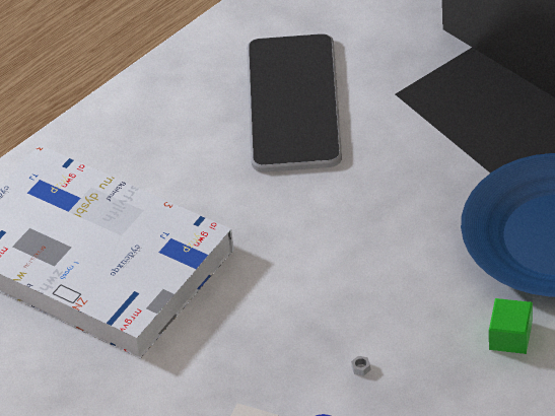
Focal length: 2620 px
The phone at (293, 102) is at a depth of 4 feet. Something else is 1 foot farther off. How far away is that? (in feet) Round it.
5
